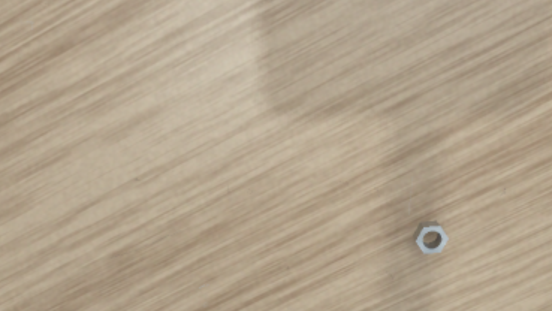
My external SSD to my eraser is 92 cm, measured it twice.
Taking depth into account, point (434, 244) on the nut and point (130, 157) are 10.6 cm apart.
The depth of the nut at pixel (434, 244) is 15.5 cm.
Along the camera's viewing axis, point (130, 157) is 15.7 cm out.
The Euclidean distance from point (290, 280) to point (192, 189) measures 4.7 cm.
